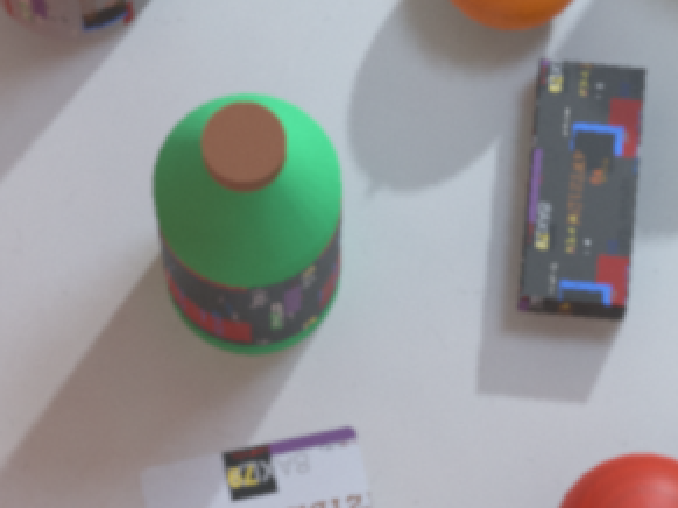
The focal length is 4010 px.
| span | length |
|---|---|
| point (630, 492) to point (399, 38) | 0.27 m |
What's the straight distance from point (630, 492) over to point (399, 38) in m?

0.27

